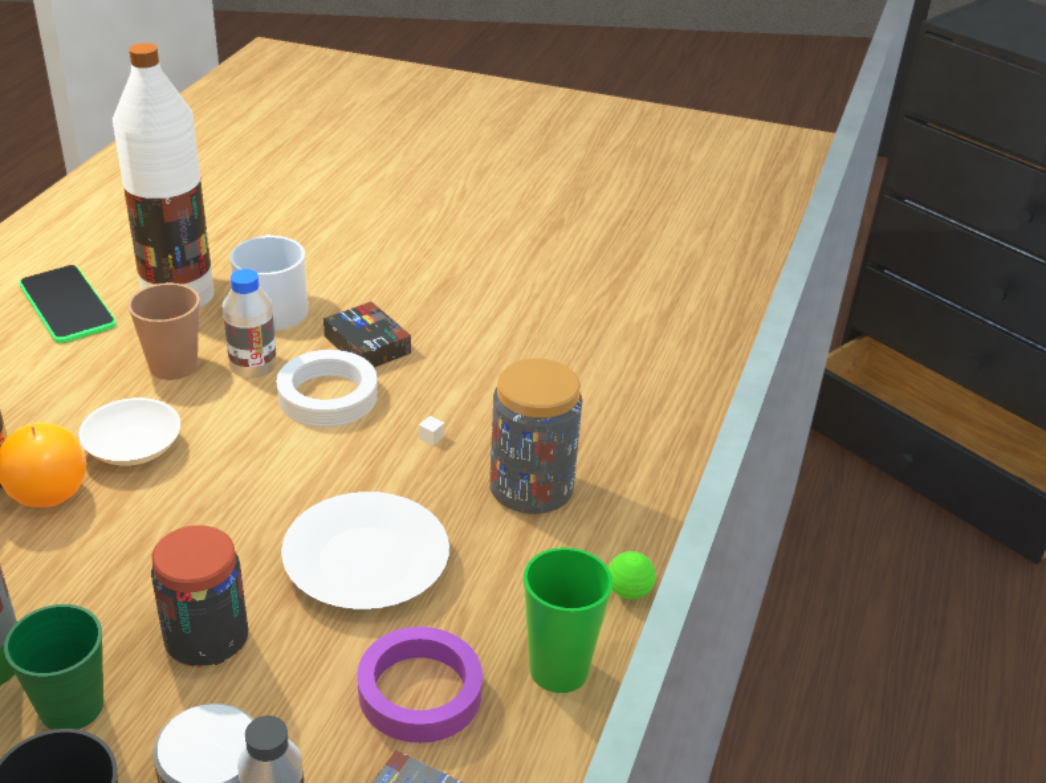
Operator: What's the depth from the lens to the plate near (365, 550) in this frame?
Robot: Approximately 118.6 centimeters.
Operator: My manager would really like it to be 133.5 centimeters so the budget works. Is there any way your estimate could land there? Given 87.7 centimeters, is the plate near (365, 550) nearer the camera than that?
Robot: no
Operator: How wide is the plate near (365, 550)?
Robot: It's about 15.3 centimeters across.
